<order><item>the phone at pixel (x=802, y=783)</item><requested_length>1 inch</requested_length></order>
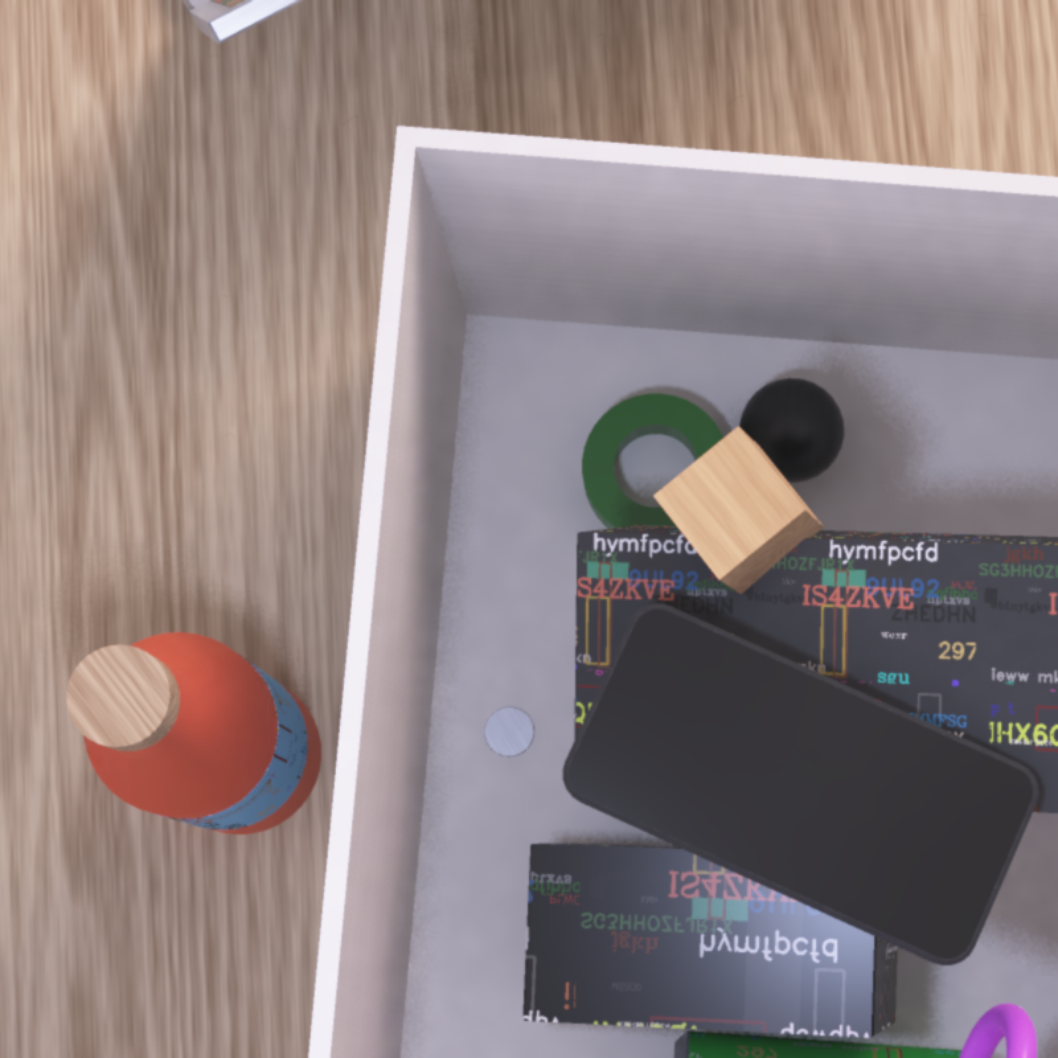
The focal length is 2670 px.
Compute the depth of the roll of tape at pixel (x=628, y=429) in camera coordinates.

The depth is 39.7 inches.

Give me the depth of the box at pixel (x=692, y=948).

Close to 36.1 inches.

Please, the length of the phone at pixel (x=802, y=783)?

That's around 5.6 inches.

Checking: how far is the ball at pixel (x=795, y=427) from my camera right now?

Roughly 39 inches from the viewpoint.

